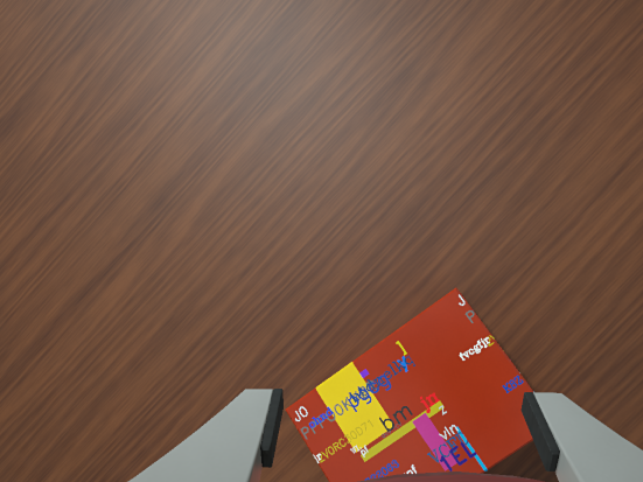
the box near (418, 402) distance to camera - 8 inches
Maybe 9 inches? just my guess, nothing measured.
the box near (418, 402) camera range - 8 inches
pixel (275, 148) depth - 11 inches
